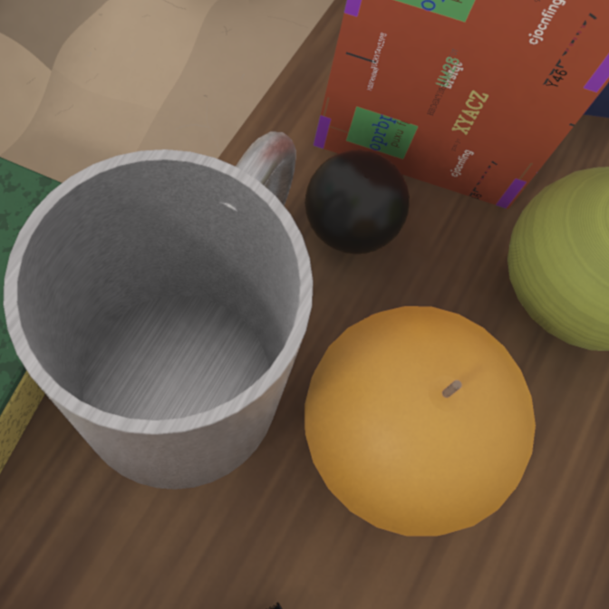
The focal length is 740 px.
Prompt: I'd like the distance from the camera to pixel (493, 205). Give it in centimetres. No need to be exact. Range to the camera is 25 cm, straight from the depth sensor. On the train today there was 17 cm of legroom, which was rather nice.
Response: 25

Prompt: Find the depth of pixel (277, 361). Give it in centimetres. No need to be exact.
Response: 14

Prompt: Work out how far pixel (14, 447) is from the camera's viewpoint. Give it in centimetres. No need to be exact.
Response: 20

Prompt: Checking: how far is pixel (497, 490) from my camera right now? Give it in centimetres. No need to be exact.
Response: 17

